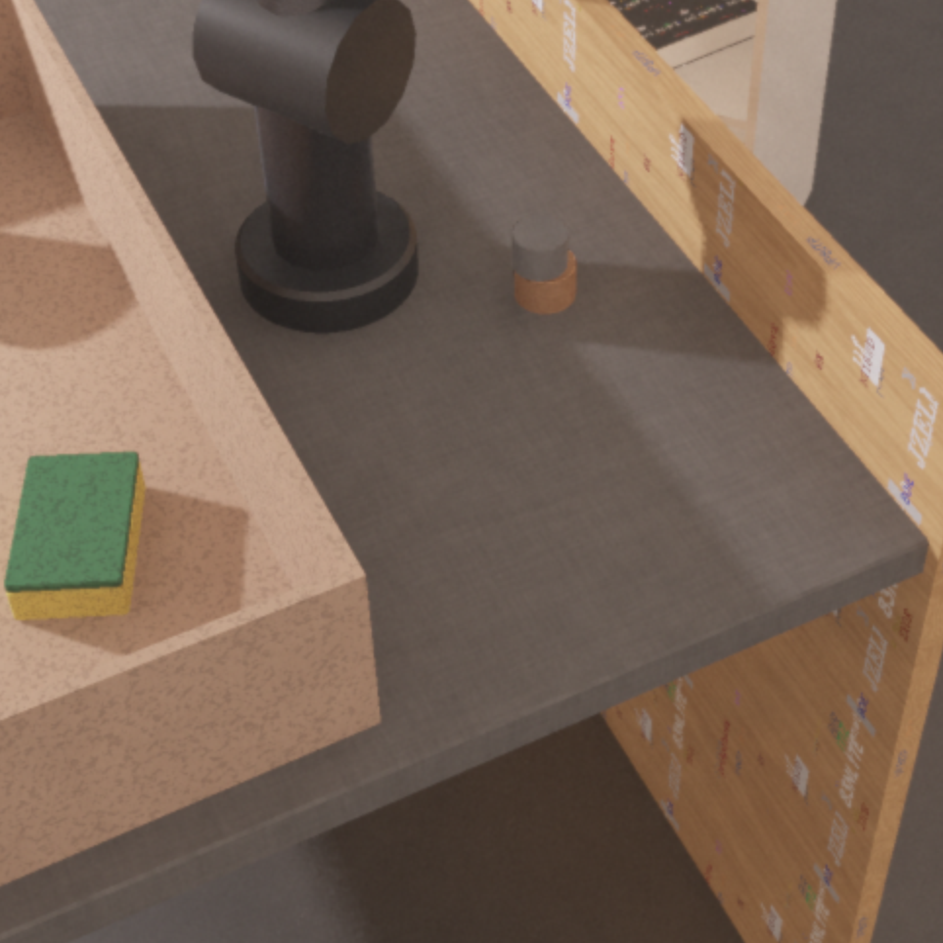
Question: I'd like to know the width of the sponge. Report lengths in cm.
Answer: ~6.7 cm

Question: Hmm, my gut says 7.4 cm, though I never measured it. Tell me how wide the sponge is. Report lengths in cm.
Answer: ~6.7 cm

